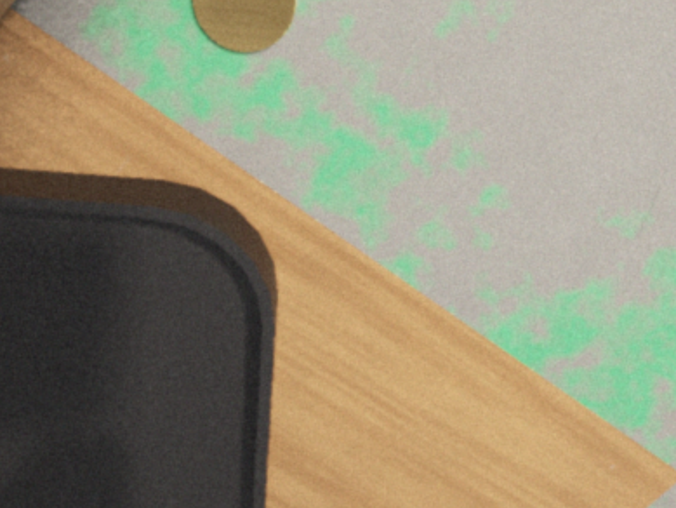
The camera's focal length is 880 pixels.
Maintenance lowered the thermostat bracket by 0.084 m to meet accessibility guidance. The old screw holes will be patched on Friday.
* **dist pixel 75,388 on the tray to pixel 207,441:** 0.038 m
